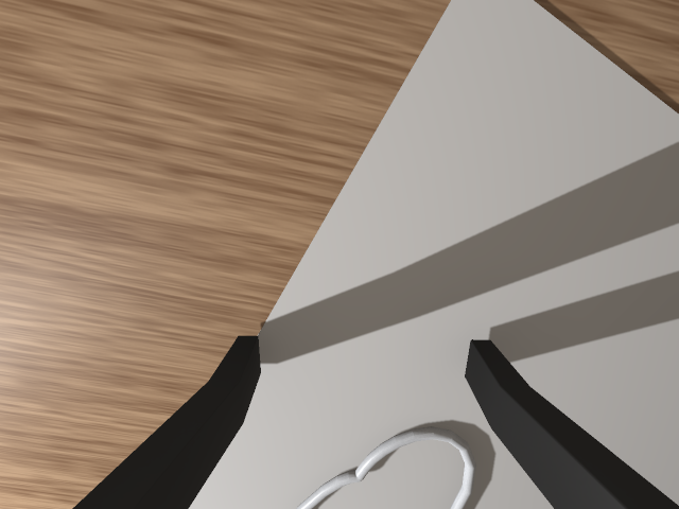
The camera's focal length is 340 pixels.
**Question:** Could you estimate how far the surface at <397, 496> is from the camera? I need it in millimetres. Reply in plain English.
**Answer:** The surface at <397, 496> sits 176 millimetres from the camera.

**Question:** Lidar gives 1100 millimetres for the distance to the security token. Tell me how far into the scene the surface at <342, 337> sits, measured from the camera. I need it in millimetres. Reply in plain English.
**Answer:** The distance between the lens and the surface at <342, 337> is 142 millimetres.

